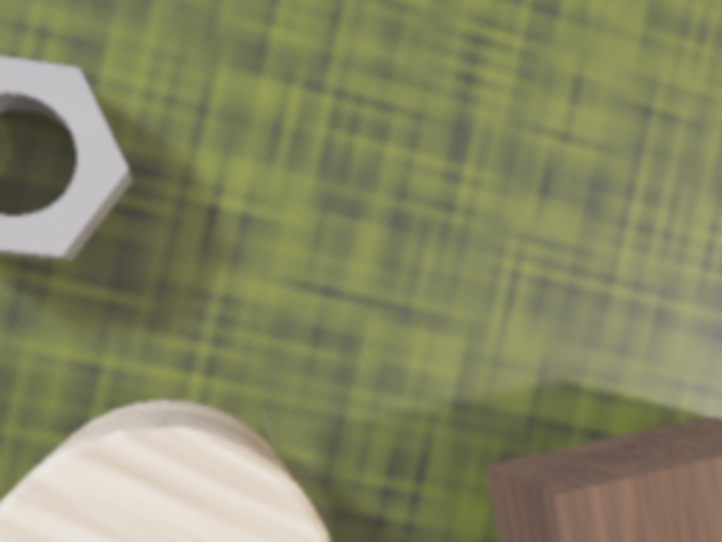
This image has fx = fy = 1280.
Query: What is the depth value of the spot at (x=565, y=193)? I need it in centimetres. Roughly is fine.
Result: 26 centimeters
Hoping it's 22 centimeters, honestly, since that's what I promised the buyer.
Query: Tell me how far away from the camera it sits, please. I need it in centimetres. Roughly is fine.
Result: 26 centimeters
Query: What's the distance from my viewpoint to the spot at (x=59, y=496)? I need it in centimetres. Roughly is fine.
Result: 18 centimeters
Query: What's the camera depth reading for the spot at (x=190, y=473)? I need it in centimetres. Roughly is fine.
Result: 18 centimeters
